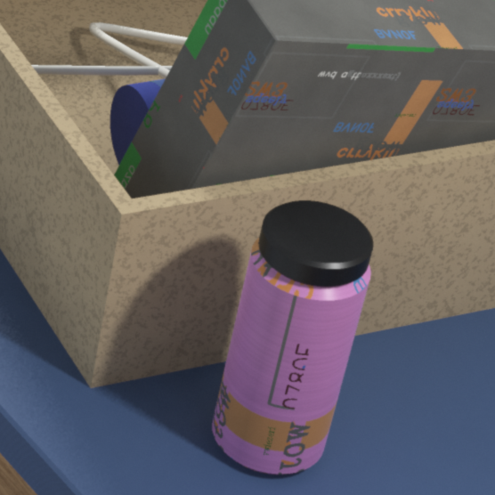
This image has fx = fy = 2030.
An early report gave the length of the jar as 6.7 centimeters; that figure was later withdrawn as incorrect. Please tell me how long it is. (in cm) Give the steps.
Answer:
Distance ≈ 105.6 cm
Endpoints: (262, 471), (324, 203)
Size in the image = sqrt((324 - 262)^2 + (471 - 203)^2) = 275 px
True size = distance * size in the image / focal length = 105.6 * 275 / 2030 = 14.3 cm
